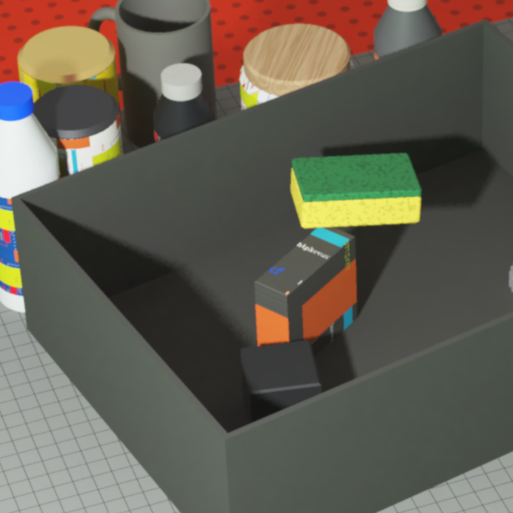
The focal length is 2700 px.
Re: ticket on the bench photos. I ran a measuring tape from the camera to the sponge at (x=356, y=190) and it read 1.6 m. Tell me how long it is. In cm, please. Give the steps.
Distance from the camera: about 160.0 cm (your figure)
Edge pixels: (292, 193), (420, 187)
Size in pixels = sqrt((420 - 292)^2 + (193 - 187)^2) = 128 px
Physical size = distance from the camera * size in pixels / focal length = 160.0 * 128 / 2700 = 7.6 cm
